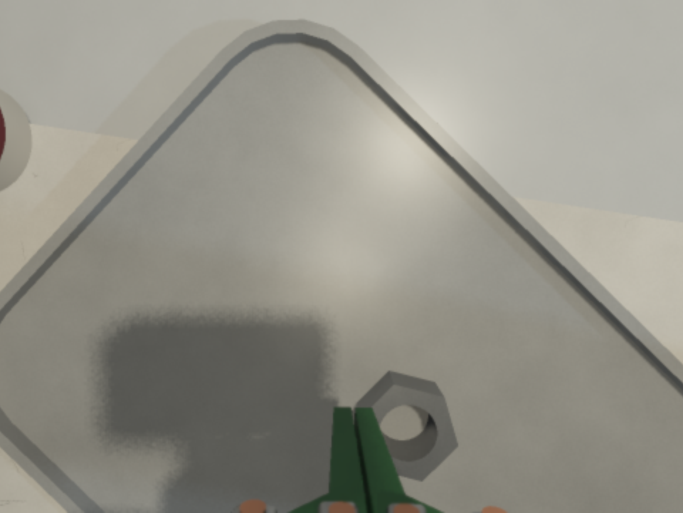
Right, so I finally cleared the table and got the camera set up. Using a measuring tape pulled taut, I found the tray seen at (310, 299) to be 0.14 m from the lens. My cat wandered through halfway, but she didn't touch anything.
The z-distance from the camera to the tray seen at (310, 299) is 0.14 m.
